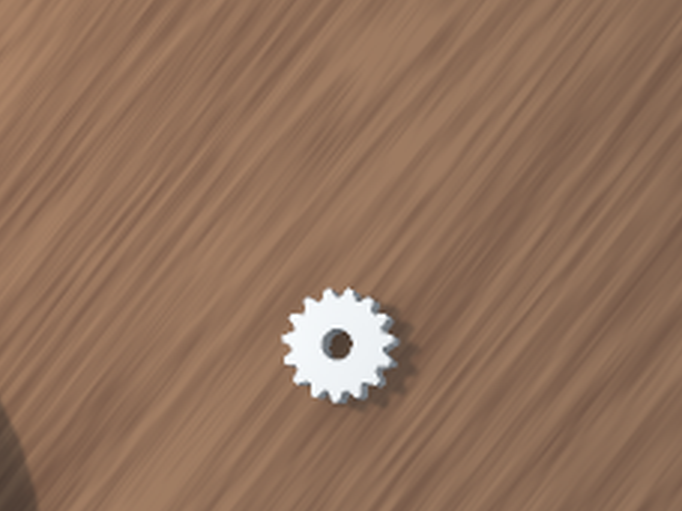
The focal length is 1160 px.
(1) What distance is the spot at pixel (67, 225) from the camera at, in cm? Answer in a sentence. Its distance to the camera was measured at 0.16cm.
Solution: That 0.16cm doesn't fit this picture. I'd estimate 45.9cm.
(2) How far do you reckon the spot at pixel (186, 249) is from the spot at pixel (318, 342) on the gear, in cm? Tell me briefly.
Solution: Looks like 6.8cm.
